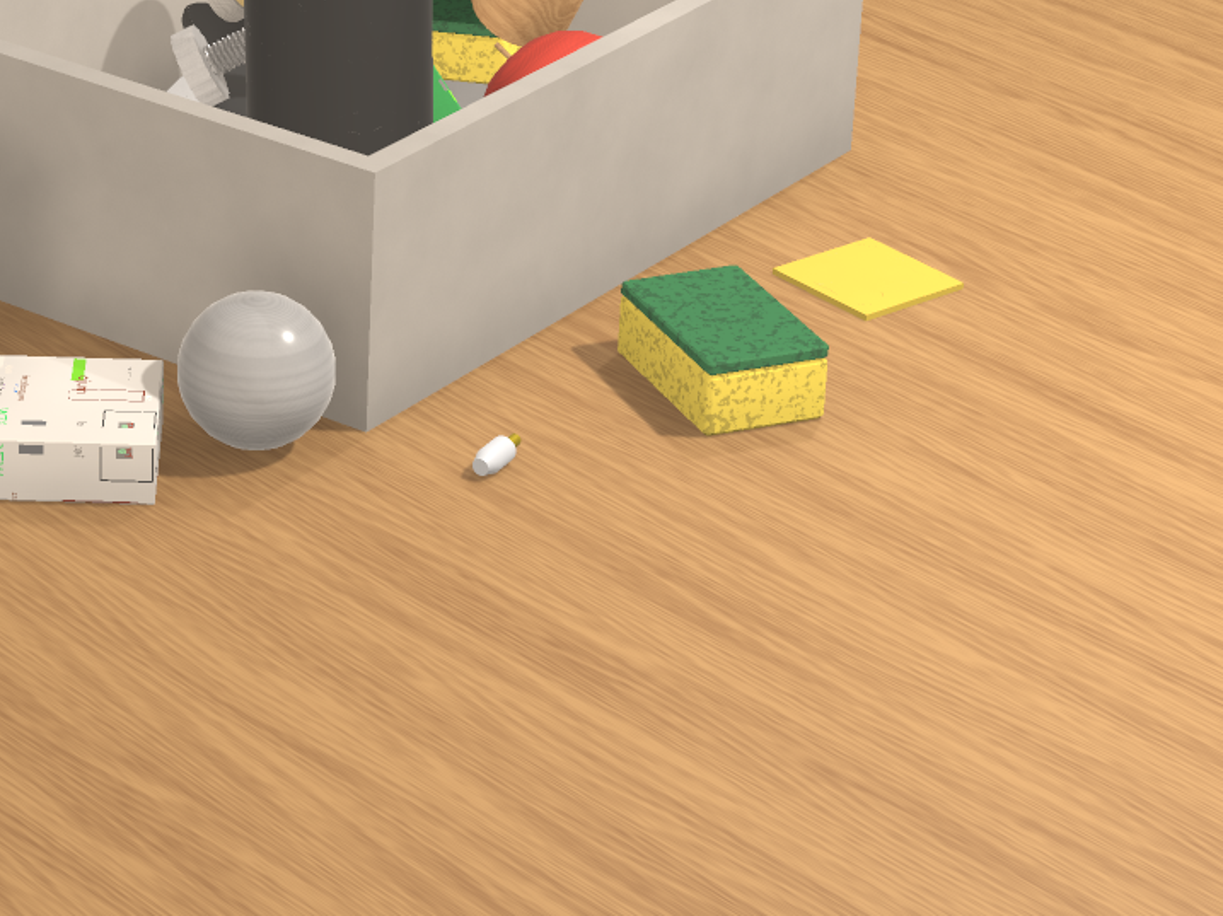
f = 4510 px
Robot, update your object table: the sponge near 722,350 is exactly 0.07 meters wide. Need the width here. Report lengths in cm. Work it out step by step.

True size ≈ 7.0 cm (as stated)
No estimate is needed, so the answer is 7.0 cm.
